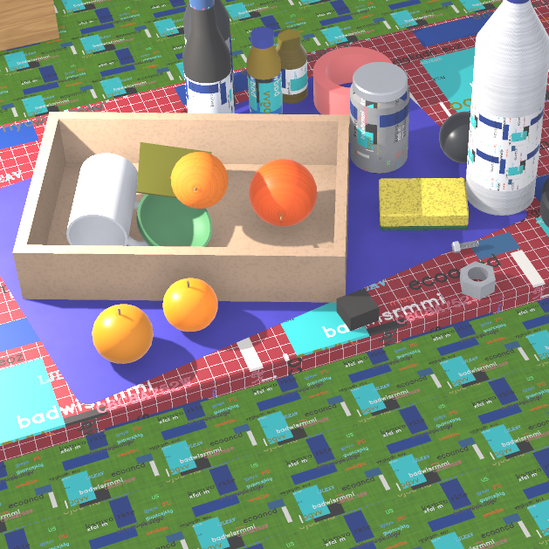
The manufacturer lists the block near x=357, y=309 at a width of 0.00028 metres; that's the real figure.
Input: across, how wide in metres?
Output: 0.00028 metres can't be right. It looks like about 0.04 metres.
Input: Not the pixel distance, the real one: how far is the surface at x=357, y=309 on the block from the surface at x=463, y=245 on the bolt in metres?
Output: 0.18 metres.
